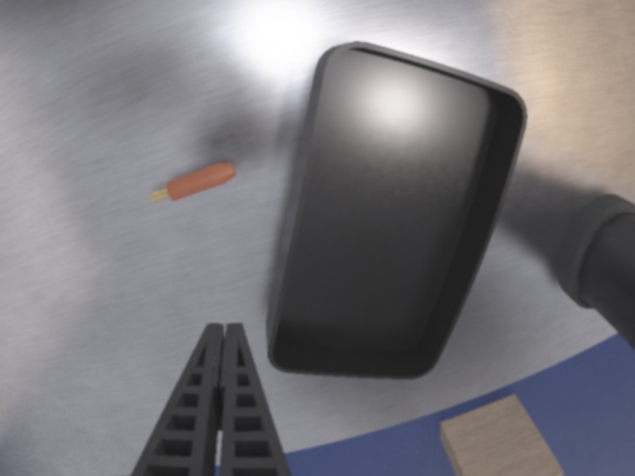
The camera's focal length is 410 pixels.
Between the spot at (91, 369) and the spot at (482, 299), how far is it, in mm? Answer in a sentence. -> Between the spot at (482, 299) and the spot at (91, 369), the distance is 281 mm.
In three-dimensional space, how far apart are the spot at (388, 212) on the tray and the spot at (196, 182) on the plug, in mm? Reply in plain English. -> Straight-line distance, the spot at (388, 212) on the tray to the spot at (196, 182) on the plug: 106 mm.
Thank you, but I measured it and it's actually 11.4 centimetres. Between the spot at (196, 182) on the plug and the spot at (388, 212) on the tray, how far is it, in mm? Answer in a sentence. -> The spot at (388, 212) on the tray and the spot at (196, 182) on the plug are 114 mm apart.
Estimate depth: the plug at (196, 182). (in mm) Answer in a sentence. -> The plug at (196, 182) sits 209 mm from the camera.
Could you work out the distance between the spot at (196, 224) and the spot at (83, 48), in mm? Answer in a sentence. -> Taking depth into account, the spot at (196, 224) and the spot at (83, 48) are 123 mm apart.
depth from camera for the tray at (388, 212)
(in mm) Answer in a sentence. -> The range from the camera to the tray at (388, 212) is 243 mm.
